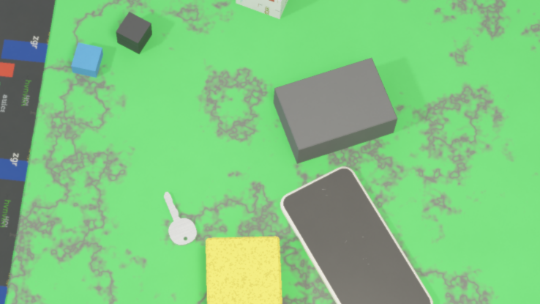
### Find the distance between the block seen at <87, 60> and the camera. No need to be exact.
139 cm.

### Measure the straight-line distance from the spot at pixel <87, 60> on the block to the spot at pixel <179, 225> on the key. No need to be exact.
18 cm.

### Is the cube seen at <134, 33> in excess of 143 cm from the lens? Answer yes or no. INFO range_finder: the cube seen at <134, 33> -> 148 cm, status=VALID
Yes.

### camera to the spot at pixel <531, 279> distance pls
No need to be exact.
143 cm.

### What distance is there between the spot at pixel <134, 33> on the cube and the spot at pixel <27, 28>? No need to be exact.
89 cm.

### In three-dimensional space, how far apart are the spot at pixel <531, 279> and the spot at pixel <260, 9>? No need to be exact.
38 cm.

